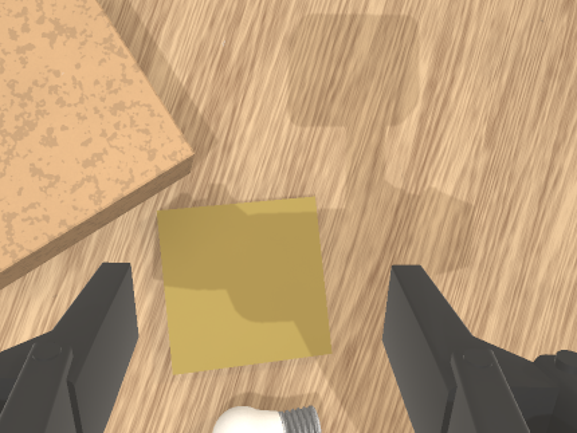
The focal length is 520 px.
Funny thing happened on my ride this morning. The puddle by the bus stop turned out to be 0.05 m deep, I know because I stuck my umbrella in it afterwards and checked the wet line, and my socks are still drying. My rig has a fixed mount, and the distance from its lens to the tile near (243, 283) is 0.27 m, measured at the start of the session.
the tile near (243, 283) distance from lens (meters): 0.27
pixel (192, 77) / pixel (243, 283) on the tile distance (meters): 0.11
